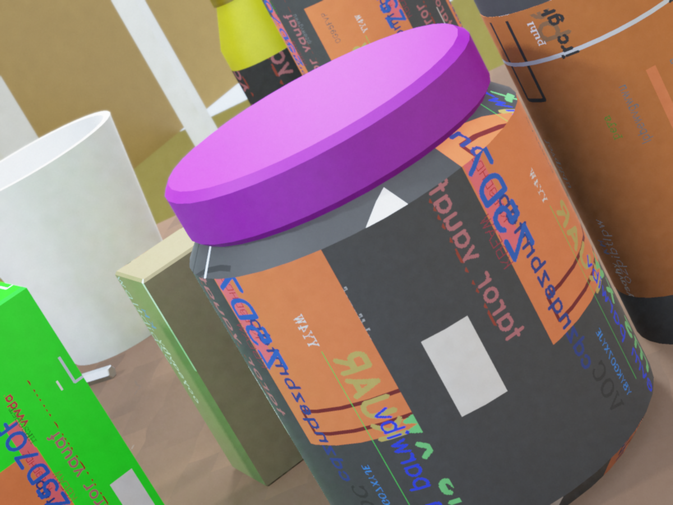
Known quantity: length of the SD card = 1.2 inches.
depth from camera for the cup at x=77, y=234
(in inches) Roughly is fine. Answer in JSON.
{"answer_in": 23}
